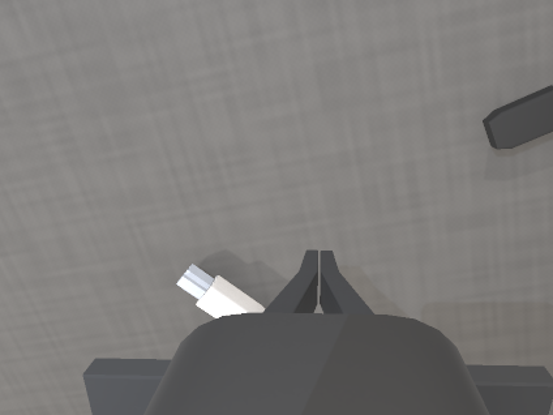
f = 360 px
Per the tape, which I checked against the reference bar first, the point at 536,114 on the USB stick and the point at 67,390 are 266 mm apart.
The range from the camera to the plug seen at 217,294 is 166 mm.
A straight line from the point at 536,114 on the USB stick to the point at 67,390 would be 266 mm long.
